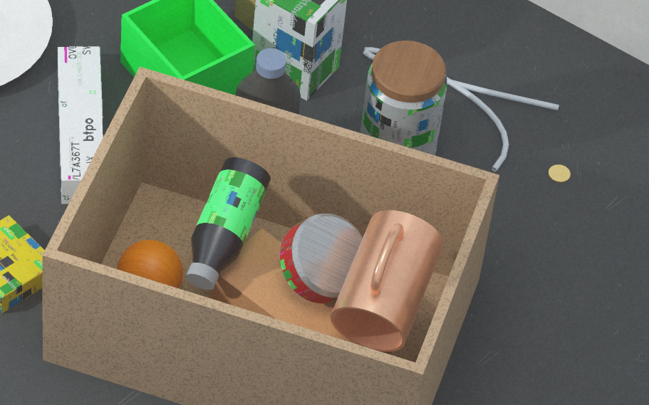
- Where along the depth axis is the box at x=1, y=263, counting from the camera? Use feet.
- 9.1 feet
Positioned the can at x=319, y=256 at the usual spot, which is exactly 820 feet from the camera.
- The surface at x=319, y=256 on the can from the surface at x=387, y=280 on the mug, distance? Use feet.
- 0.3 feet
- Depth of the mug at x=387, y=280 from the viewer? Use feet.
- 8.6 feet
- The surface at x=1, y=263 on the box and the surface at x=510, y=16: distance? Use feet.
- 2.2 feet
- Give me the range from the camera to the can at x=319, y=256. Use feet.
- That 820 feet doesn't fit this picture. I'd estimate 8.8 feet.
